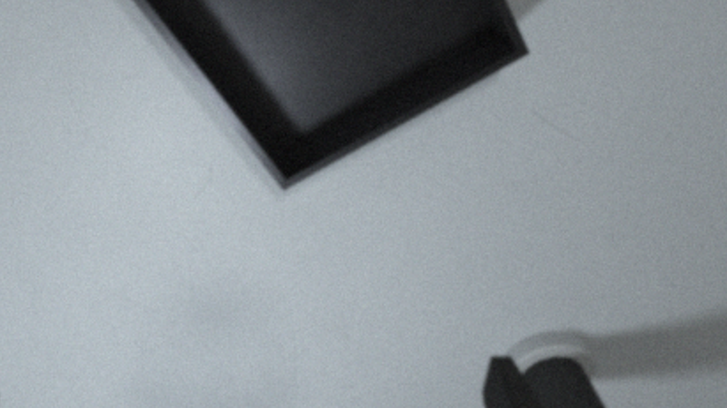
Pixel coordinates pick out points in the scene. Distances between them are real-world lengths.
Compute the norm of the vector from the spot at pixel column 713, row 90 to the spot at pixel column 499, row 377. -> 467 millimeters.
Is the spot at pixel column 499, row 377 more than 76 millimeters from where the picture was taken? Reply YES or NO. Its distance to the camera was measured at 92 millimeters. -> YES.
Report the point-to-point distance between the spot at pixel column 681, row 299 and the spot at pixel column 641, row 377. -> 113 millimeters.
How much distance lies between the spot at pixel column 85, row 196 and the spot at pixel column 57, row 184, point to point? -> 24 millimeters.
